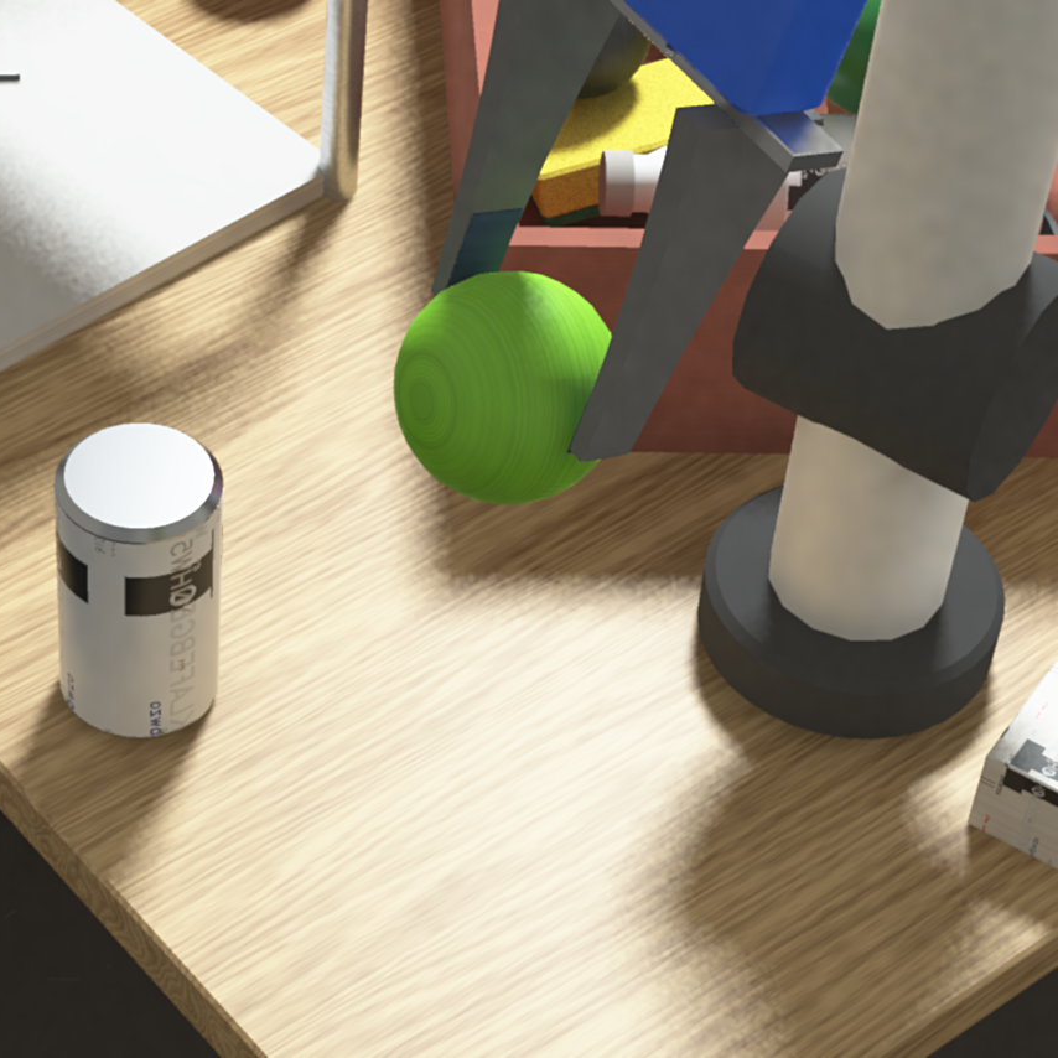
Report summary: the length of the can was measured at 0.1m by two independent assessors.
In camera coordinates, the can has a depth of 0.94m.
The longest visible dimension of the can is 0.1m.
